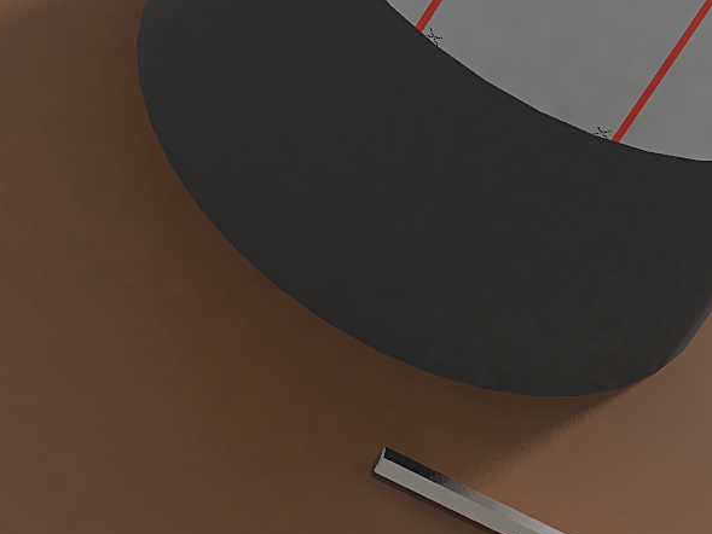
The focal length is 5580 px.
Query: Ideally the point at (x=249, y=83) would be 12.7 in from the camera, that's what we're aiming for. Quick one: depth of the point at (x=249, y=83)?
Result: 24.5 in
